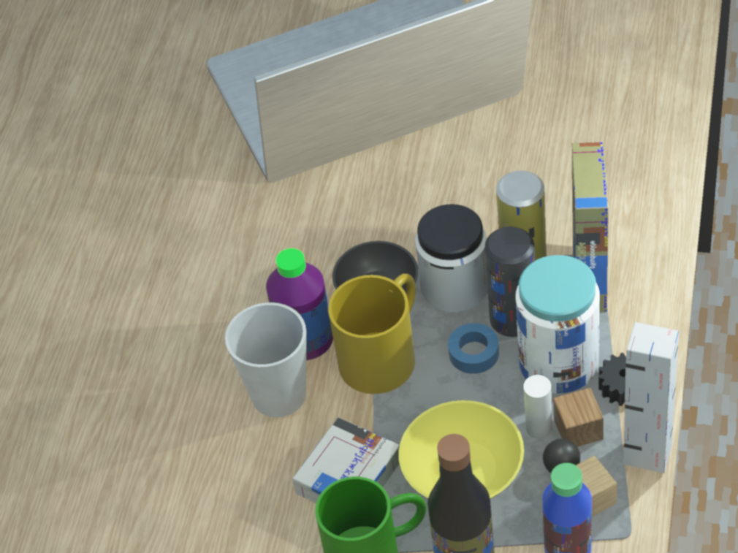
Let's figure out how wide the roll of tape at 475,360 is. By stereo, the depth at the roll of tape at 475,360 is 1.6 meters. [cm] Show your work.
Depth ≈ 160.0 cm (given)
Opposite edges: (448, 348), (498, 348)
Span in the image = 498 - 448 = 50 px
Focal length ≈ 1850 px
Actual span = depth * span in the image / focal length = 160.0 * 50 / 1850 = 4.3 cm
